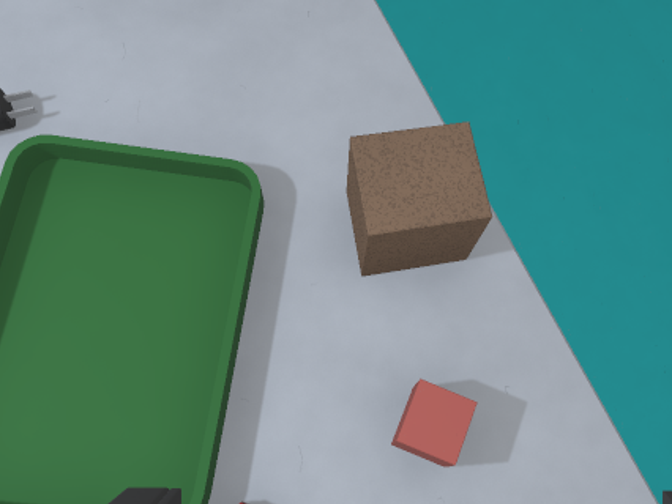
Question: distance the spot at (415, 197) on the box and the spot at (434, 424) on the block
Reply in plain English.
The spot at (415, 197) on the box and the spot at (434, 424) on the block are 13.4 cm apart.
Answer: The distance from the spot at (415, 197) on the box to the spot at (434, 424) on the block is 13.4 cm.

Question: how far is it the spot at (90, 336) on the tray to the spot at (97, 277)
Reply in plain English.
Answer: Straight-line distance, the spot at (90, 336) on the tray to the spot at (97, 277): 3.8 cm.

